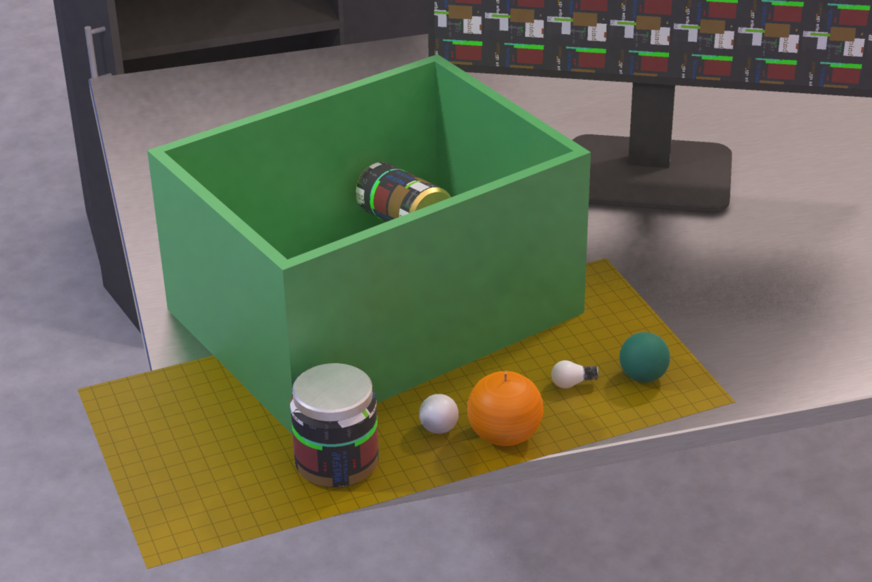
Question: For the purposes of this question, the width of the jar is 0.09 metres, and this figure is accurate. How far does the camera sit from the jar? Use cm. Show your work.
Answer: True size ≈ 9.0 cm (your figure)
Opposite edges: (292, 427), (377, 423)
Size in pixels = √((377 - 292)² + (427 - 423)²) = 85 px
Focal length ≈ 1720 px
Distance = focal length · true size / size in pixels = 1720 · 9.0 / 85 = 182.1 cm
